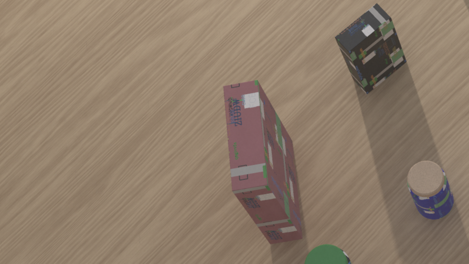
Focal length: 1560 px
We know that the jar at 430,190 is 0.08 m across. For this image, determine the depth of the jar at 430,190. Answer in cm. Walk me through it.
Actual size = 8.0 cm (given)
Edges: (412, 196), (448, 183)
Size in the image = sqrt((448 - 412)^2 + (196 - 183)^2) = 38 px
Depth = focal length * actual size / size in the image = 1560 * 8.0 / 38 = 328.4 cm
